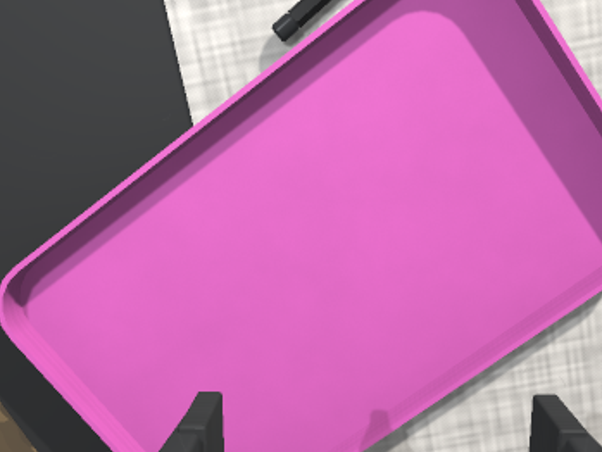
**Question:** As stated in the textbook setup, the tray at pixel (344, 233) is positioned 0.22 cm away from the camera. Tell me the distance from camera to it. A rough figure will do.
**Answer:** About 0.22 meters, going by the photo. Is 0.22 cm a typo?

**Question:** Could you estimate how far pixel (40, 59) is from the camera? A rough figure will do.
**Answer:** 0.22 meters

